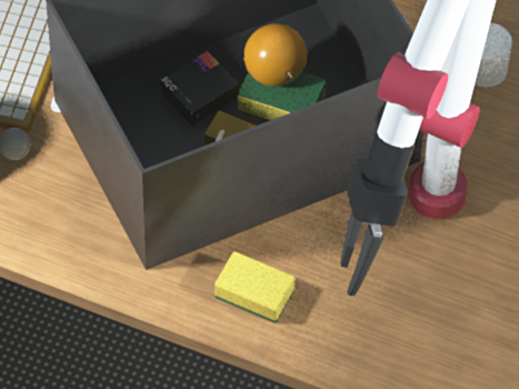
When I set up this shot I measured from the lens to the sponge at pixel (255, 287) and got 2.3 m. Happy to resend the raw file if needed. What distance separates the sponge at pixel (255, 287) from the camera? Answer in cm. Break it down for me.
Depth: about 230.0 cm, as given
There's nothing to calculate: the depth is 230.0 cm.
